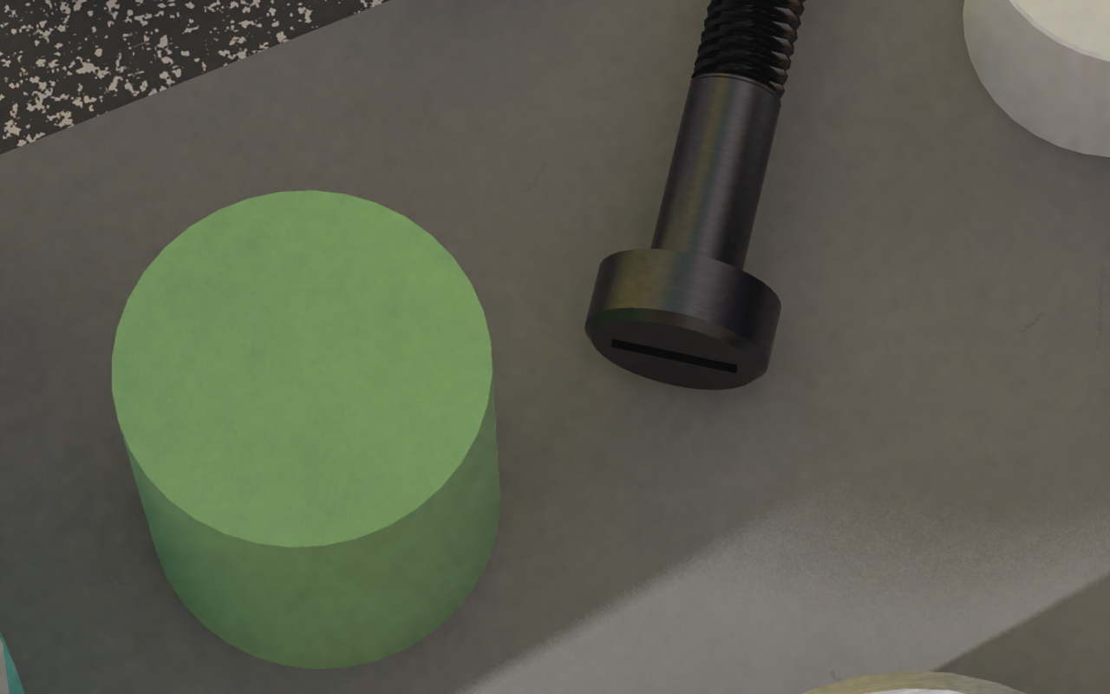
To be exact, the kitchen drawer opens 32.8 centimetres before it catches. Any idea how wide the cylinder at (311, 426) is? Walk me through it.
Distance from the camera ~ 67.6 cm
Edges: (124, 441), (494, 418)
Span in pixels = sqrt((494 - 124)**2 + (441 - 418)**2) = 371 px
Focal length ~ 4500 px
Real span = distance from the camera * span in pixels / focal length = 67.6 * 371 / 4500 = 5.6 cm
